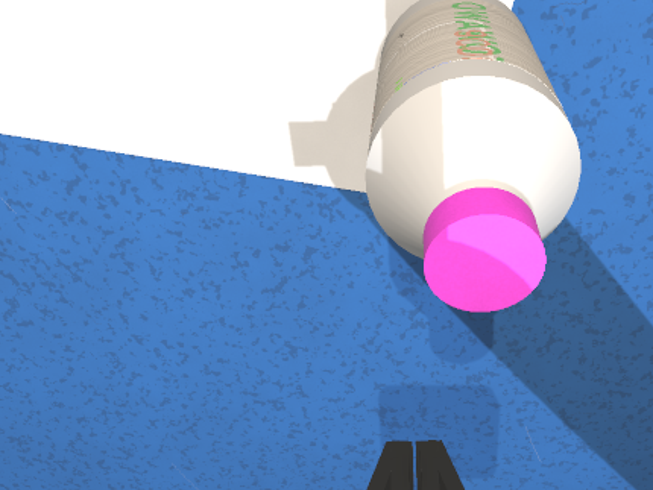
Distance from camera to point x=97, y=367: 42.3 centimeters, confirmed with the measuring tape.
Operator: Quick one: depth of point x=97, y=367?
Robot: You said it's 42.3 centimeters.
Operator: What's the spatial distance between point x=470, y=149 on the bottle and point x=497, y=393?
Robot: I get 27 centimeters.
